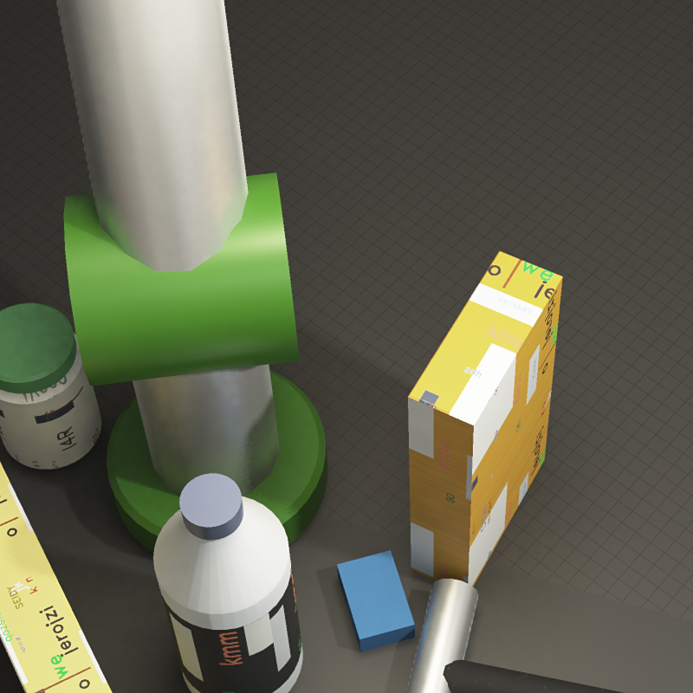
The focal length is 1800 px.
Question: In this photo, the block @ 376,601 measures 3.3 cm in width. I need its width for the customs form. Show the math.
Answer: Physical span ≈ 3.3 cm (given)
So the width is 3.3 cm.
